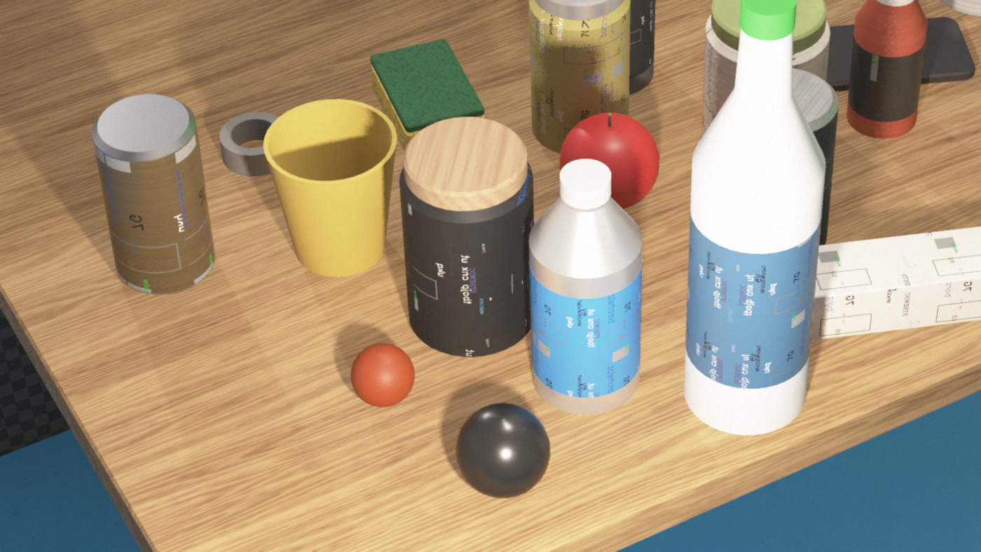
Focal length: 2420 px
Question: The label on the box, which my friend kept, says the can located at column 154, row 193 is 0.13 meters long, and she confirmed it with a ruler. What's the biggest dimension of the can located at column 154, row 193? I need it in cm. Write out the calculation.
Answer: Real size ≈ 13.0 cm, as given
Answer: 13.0 cm
